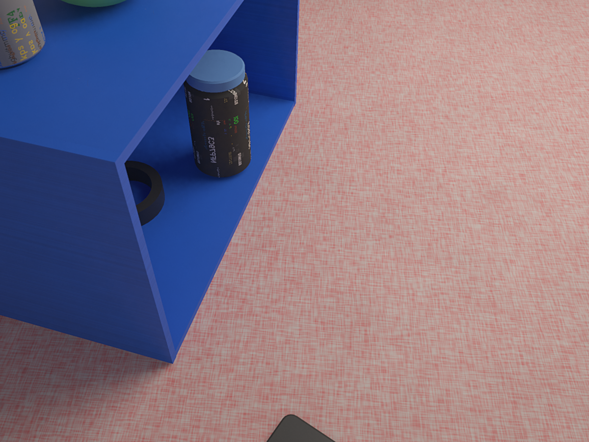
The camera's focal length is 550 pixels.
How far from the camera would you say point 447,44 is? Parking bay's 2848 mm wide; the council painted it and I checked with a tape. ~994 mm
